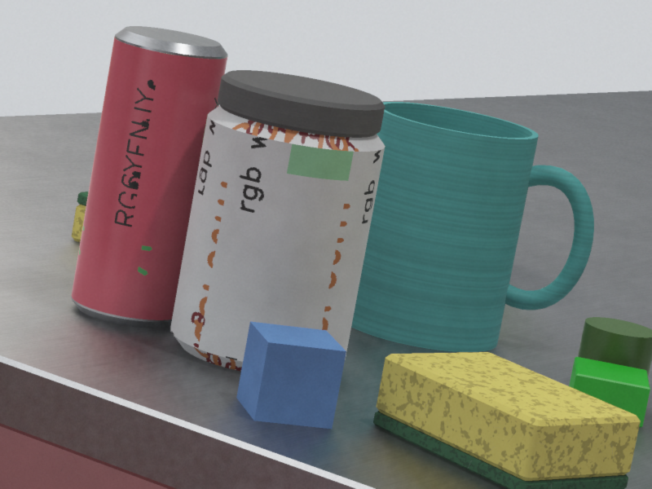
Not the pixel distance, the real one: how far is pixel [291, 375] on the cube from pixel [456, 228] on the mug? about 8.2 in
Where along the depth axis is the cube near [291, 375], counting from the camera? about 44.9 in
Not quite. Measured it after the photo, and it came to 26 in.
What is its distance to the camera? 26 in
